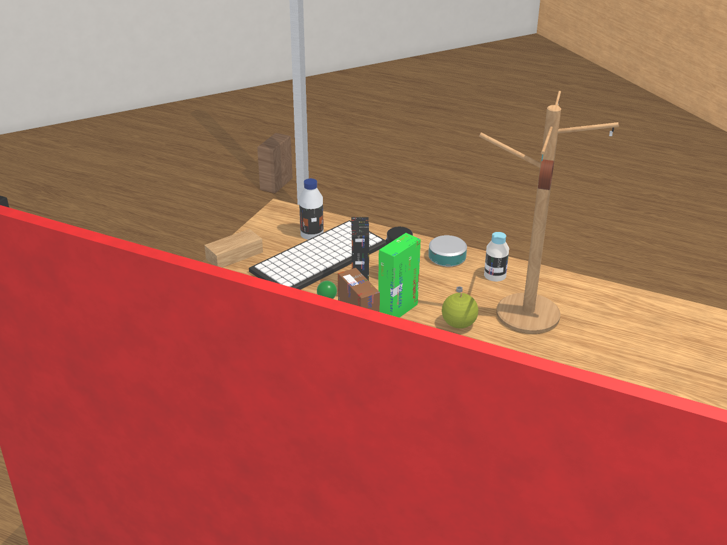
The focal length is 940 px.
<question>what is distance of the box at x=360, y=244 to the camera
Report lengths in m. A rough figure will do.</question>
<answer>~1.9 m</answer>
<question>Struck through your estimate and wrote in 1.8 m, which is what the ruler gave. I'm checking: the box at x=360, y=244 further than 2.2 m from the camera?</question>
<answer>nope</answer>
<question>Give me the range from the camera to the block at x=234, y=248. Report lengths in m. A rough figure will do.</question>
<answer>~2 m</answer>
